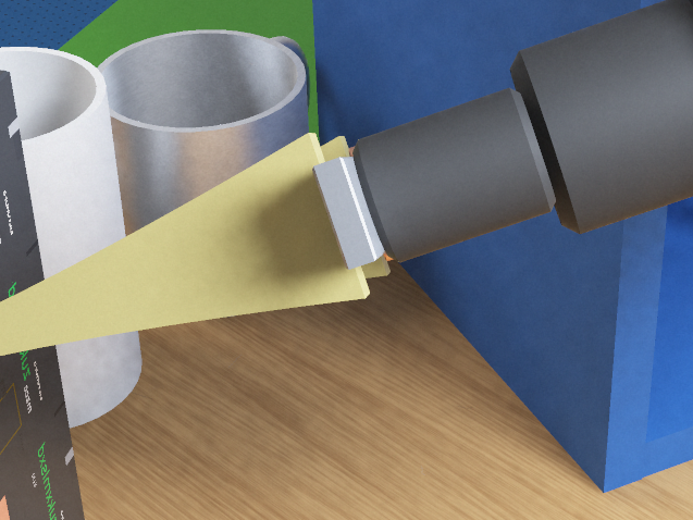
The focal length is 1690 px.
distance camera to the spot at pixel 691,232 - 643 mm.
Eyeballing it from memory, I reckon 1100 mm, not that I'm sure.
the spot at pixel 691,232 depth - 643 mm.
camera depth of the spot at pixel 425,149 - 321 mm.
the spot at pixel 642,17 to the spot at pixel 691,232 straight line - 313 mm.
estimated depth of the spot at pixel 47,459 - 503 mm.
